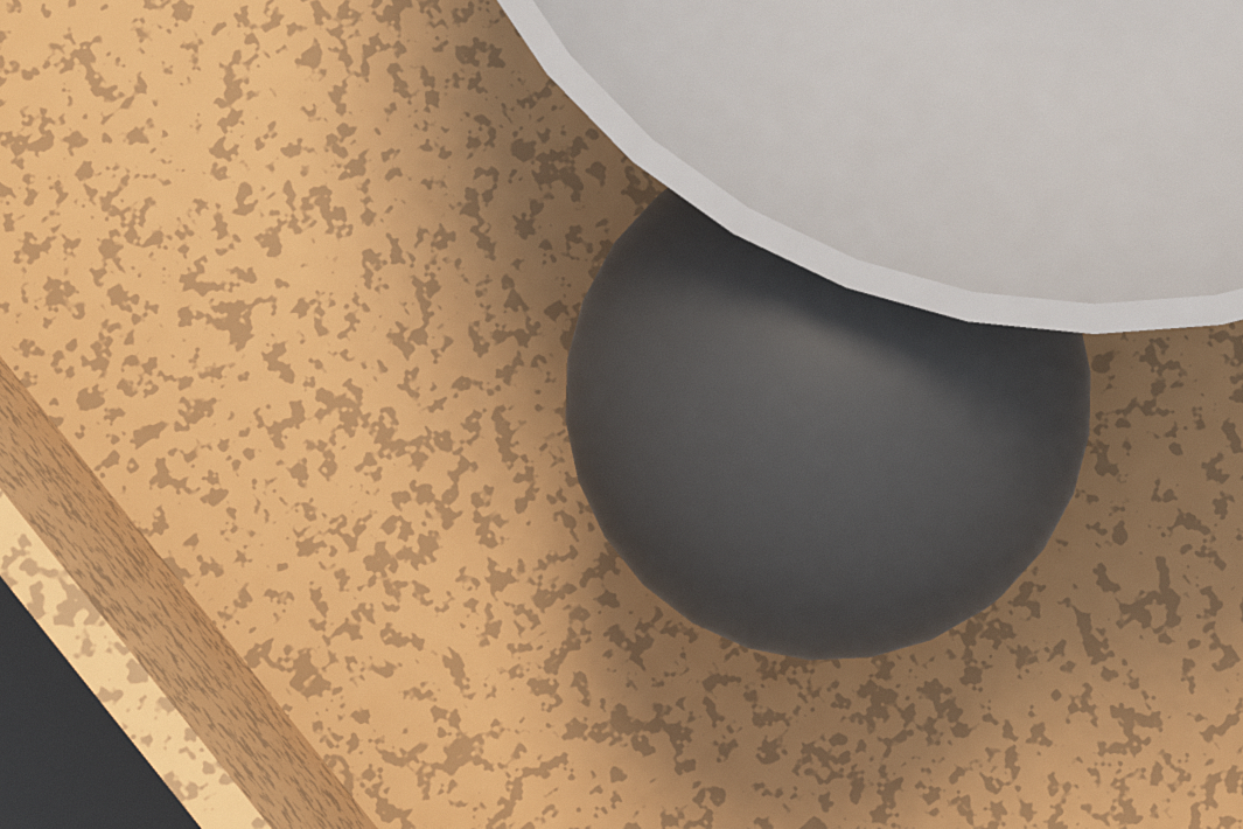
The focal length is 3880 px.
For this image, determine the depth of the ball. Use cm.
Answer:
39.2 cm
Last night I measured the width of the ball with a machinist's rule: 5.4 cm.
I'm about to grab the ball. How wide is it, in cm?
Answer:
5.4 cm
